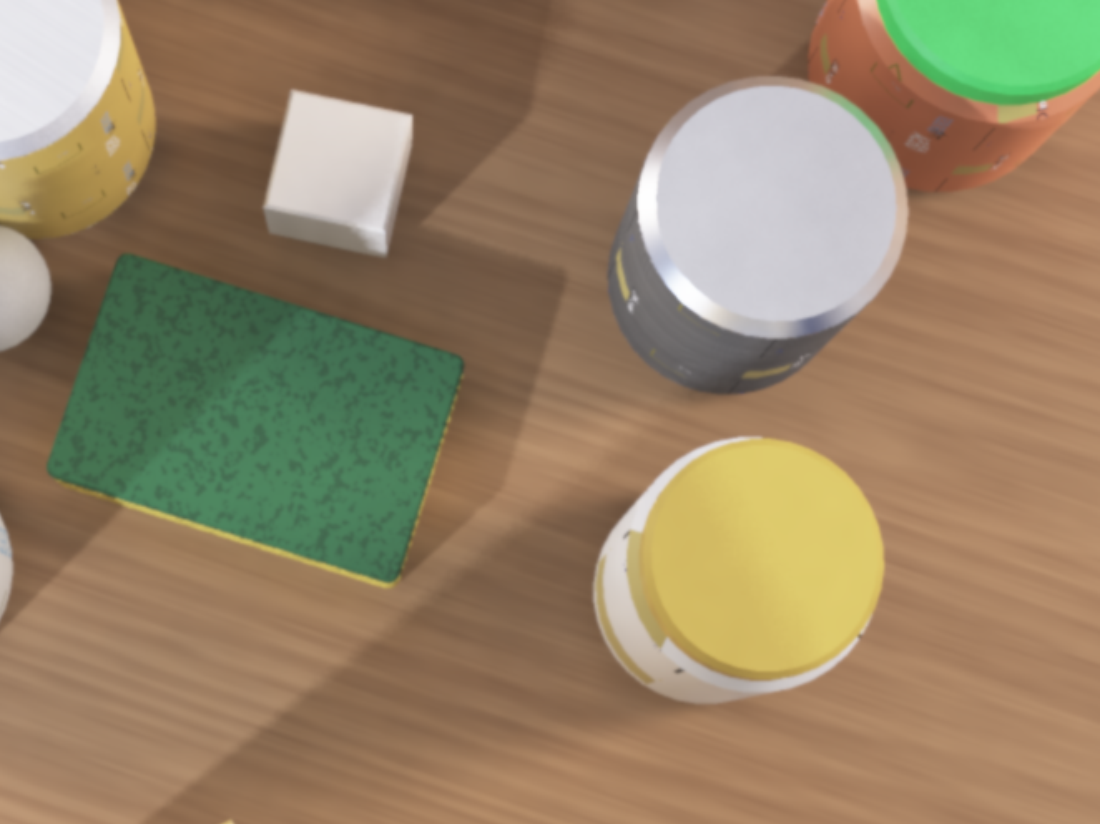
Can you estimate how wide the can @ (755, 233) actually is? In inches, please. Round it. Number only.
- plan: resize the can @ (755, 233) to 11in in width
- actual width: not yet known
3
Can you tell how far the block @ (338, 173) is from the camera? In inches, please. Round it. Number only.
29
